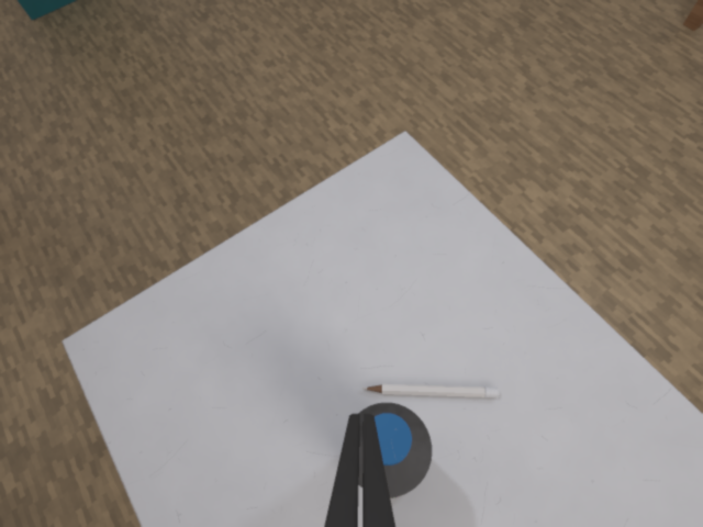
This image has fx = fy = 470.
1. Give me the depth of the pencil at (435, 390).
484 mm.
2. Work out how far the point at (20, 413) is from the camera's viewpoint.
1177 mm.
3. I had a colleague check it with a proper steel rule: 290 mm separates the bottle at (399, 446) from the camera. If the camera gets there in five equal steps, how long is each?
58 mm.
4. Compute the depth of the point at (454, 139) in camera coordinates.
1474 mm.
